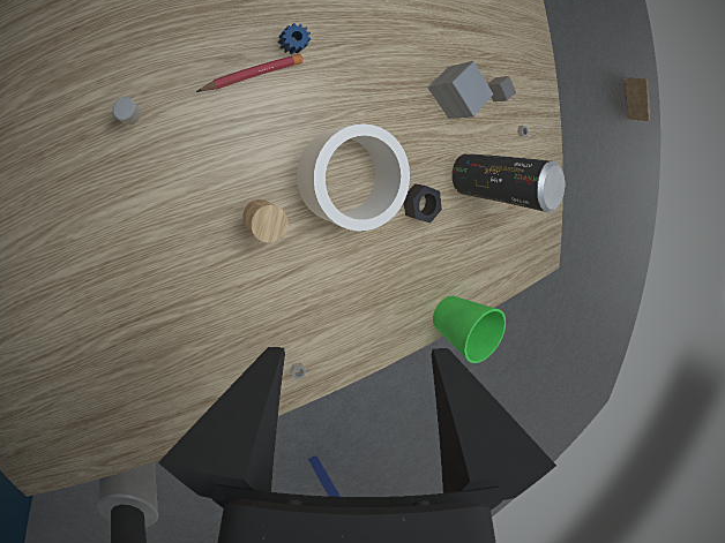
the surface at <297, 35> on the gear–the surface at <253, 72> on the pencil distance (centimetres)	5.6
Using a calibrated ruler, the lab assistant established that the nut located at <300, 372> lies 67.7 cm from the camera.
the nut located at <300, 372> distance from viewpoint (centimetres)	67.7
